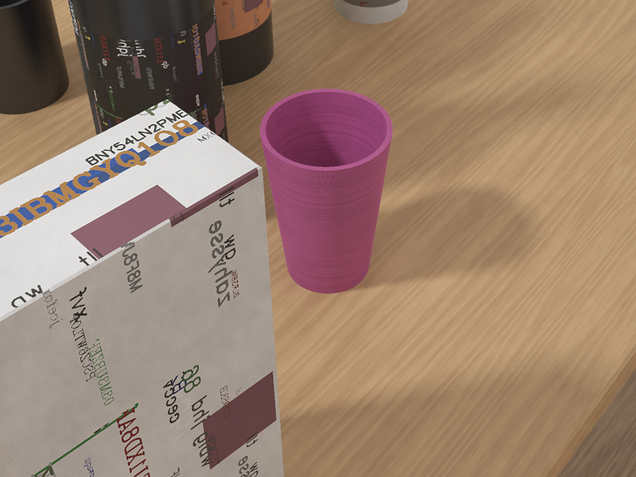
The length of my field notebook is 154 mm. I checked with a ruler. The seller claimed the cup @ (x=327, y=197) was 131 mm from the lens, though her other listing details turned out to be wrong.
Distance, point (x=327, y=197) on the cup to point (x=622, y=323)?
189 mm
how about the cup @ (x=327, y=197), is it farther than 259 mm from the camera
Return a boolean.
true
